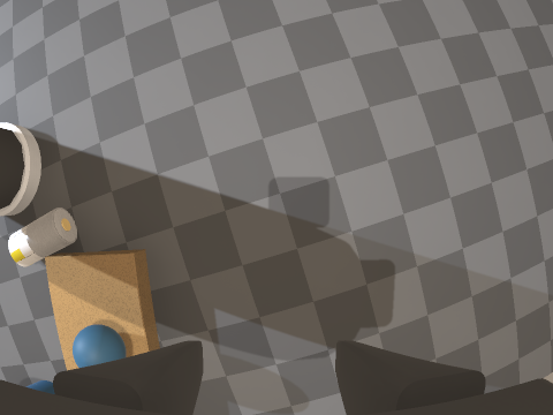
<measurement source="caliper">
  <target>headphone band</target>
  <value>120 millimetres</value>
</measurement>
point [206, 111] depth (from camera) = 270 millimetres
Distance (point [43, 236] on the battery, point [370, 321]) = 277 millimetres
